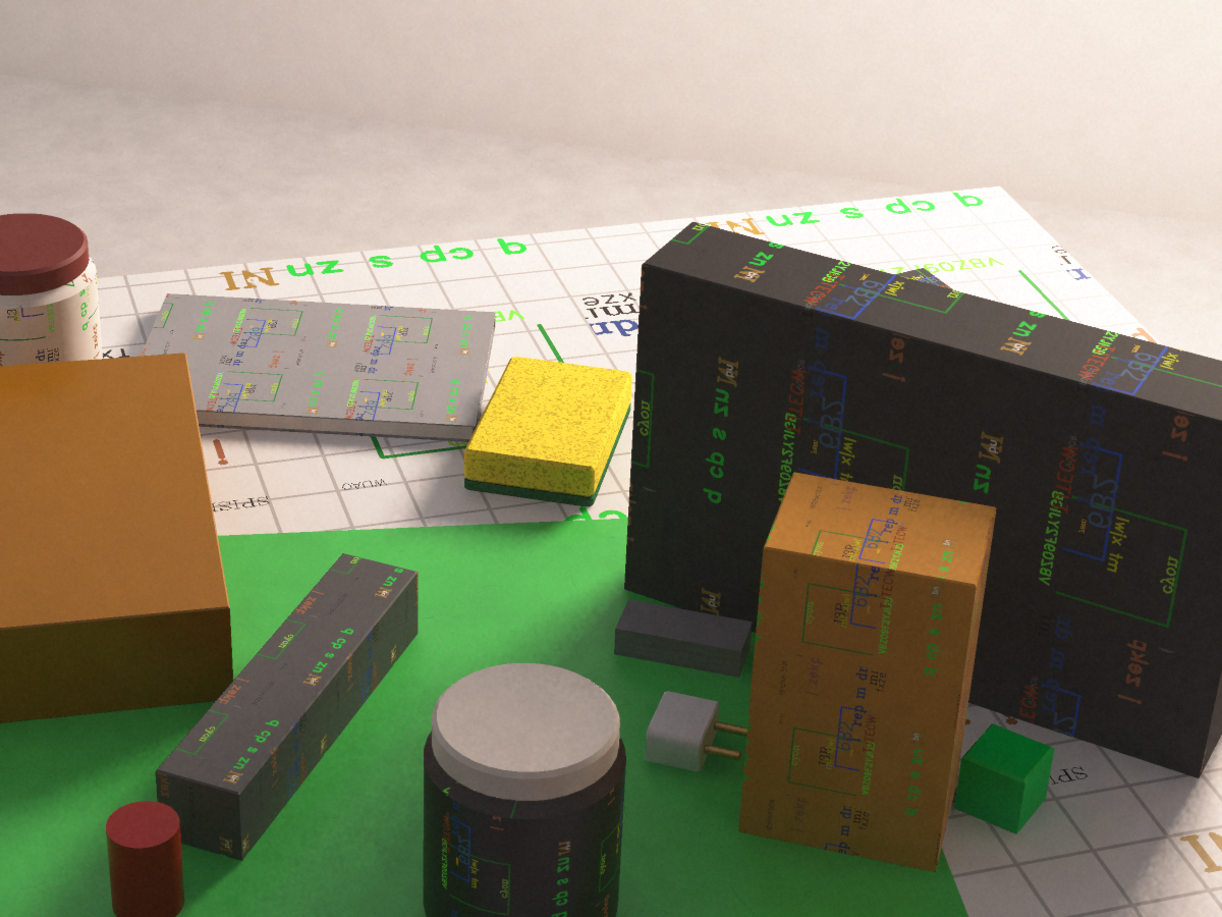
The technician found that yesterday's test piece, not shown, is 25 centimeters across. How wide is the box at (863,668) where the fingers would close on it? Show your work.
Distance: about 106.7 cm
Edge pixels: (753, 656), (969, 687)
Apparent size = sqrt((969 - 753)^2 + (687 - 656)^2) = 218 px
Focal length: about 2470 px
True size = distance * apparent size / focal length = 106.7 * 218 / 2470 = 9.4 cm
